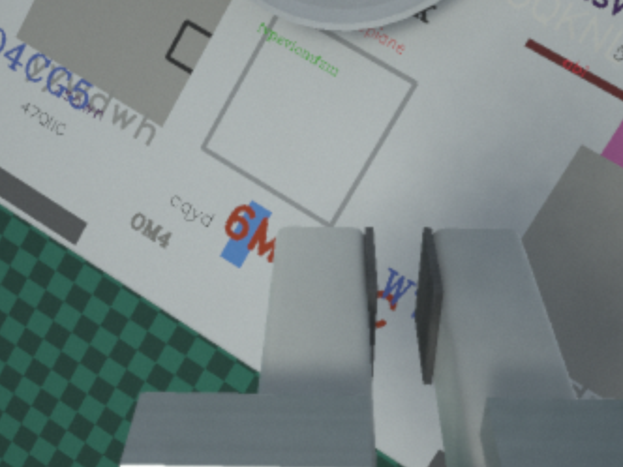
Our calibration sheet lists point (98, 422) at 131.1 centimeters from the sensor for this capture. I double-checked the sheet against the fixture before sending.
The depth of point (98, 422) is 131.1 centimeters.
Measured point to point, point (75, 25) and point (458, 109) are 22.4 centimeters apart.
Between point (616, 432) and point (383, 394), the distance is 33.2 centimeters.
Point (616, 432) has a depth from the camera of 8.3 centimeters.
